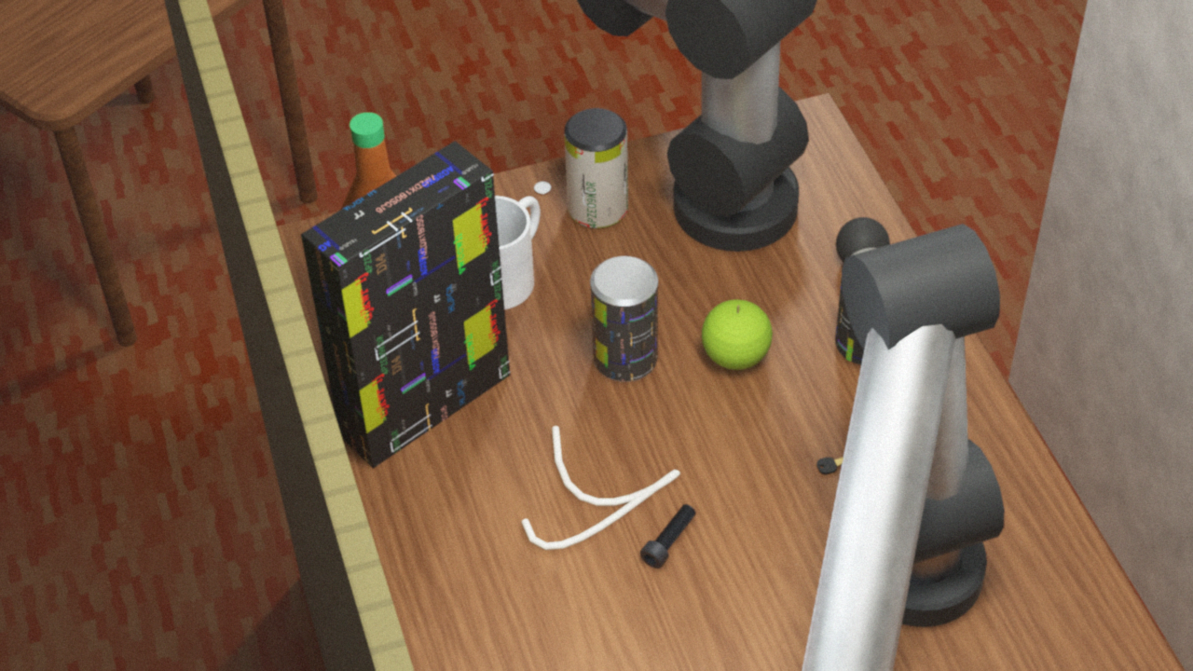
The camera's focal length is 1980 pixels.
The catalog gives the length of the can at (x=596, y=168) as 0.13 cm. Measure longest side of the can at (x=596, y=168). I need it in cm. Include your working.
0.13 cm can't be right, so I'll go by the picture.
Depth ≈ 210.3 cm
Opposite edges: (595, 108), (597, 227)
Span in the image = sqrt((597 - 595)^2 + (227 - 108)^2) = 119 px
Physical span = depth * span in the image / focal length = 210.3 * 119 / 1980 = 12.6 cm
